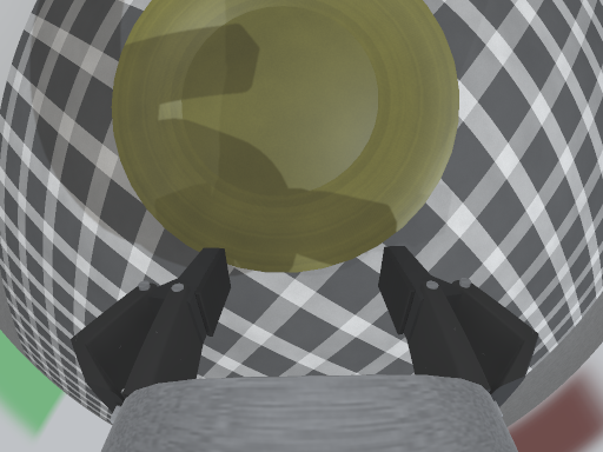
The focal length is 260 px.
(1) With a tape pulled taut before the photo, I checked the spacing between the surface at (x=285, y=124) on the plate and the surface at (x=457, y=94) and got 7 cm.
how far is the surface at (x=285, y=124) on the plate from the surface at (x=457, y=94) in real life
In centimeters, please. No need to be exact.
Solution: From what you told me, 7 cm.
